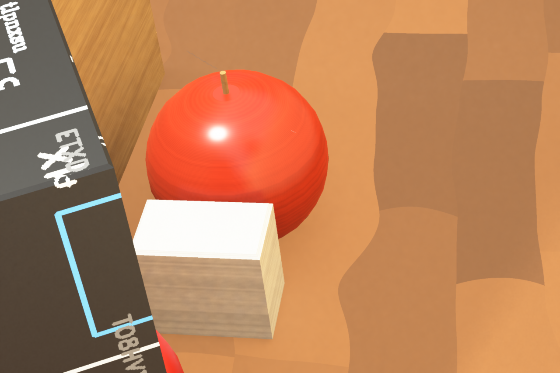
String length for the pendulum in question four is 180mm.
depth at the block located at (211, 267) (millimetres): 467
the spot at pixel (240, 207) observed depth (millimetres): 480
